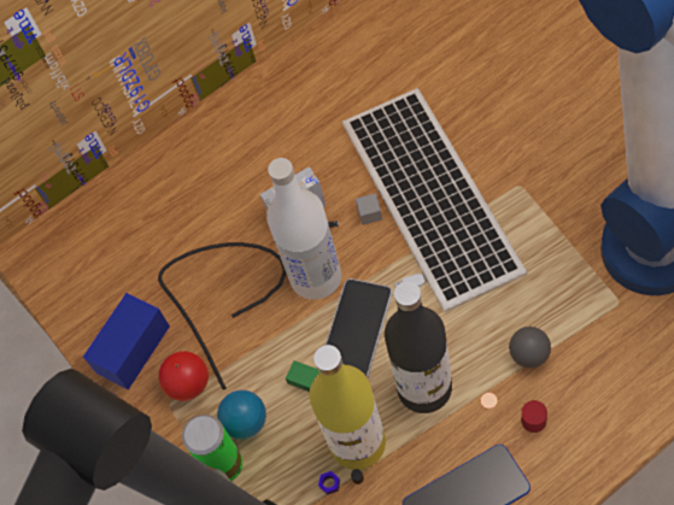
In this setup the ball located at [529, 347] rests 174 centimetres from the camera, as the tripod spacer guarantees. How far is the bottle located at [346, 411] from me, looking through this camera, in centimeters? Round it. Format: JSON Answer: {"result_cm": 156}
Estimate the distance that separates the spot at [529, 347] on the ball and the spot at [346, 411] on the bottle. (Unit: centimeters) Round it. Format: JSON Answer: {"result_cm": 33}
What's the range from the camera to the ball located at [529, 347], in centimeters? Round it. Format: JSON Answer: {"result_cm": 174}
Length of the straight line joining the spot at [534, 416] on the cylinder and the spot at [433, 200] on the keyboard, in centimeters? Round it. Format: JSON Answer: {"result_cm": 40}
